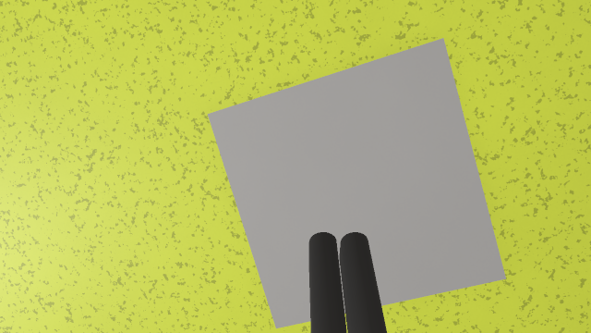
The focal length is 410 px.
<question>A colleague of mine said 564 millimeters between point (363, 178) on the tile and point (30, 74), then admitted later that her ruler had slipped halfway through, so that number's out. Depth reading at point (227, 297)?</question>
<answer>approx. 170 millimeters</answer>
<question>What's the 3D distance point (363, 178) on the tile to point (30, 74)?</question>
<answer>approx. 142 millimeters</answer>
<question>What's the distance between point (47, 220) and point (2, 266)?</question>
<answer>approx. 33 millimeters</answer>
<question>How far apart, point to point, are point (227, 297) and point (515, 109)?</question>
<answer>approx. 132 millimeters</answer>
